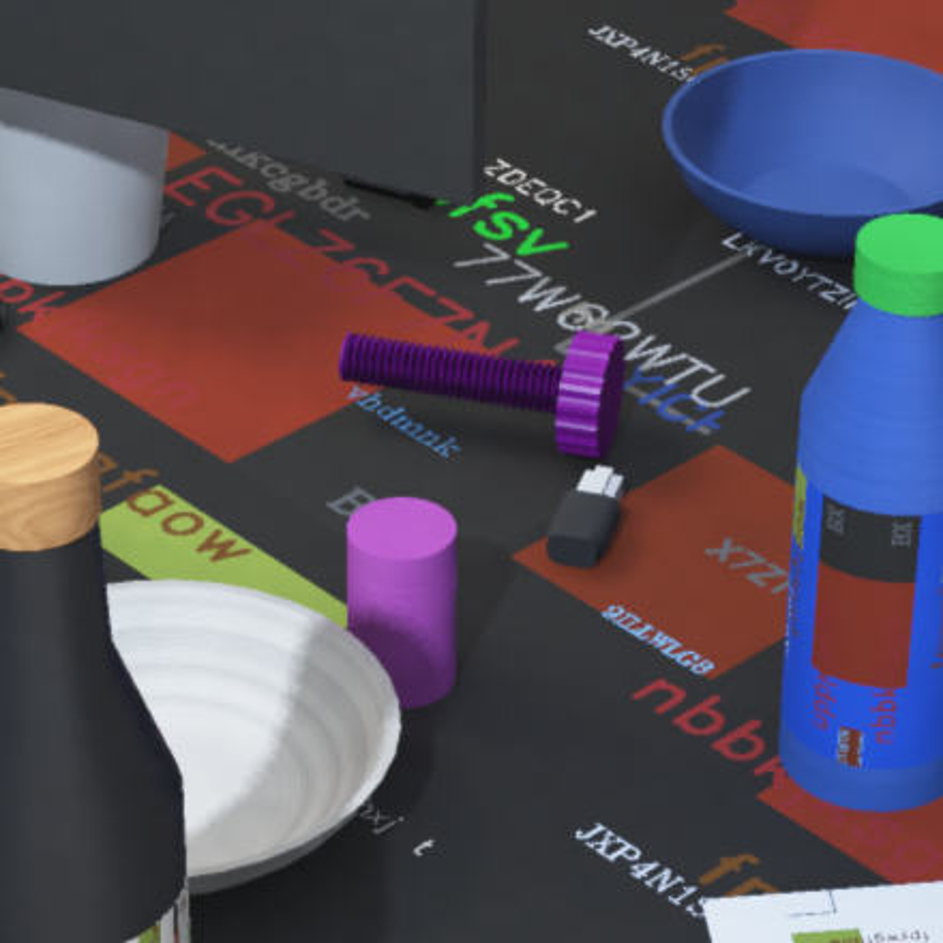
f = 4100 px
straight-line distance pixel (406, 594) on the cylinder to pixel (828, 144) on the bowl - 34.6 centimetres
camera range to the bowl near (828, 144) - 142.7 centimetres
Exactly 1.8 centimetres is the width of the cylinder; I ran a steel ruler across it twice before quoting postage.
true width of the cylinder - 1.8 centimetres
